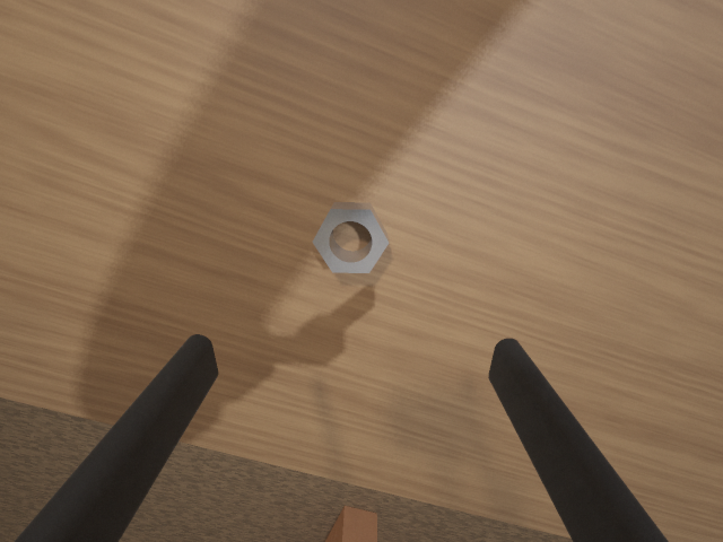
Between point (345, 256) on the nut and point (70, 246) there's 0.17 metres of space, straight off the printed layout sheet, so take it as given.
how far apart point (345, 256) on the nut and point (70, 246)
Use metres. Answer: 0.17 metres
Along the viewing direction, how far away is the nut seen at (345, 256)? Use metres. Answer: 0.176 metres
